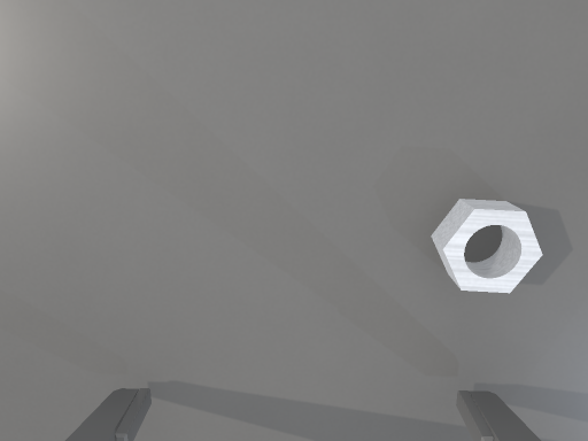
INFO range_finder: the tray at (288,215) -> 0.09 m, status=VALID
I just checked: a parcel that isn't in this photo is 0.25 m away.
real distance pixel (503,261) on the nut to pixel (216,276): 0.06 m
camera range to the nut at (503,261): 0.09 m
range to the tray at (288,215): 0.09 m
